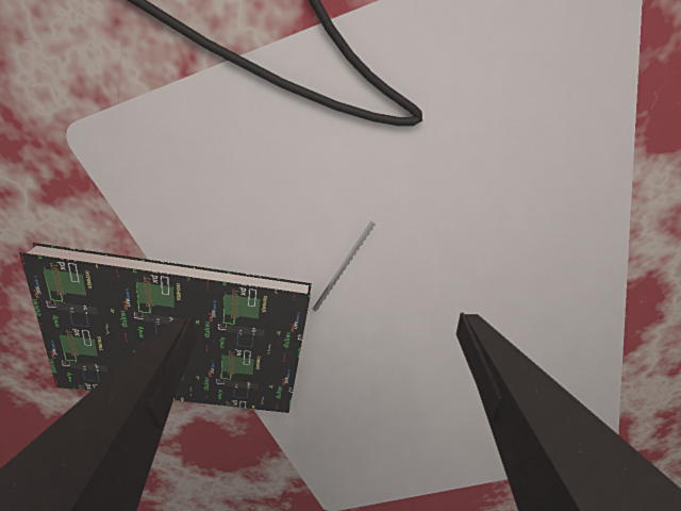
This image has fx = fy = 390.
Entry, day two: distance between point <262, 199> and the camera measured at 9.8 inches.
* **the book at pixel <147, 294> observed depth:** 10.6 inches.
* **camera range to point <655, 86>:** 8.5 inches.
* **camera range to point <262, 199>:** 9.8 inches.
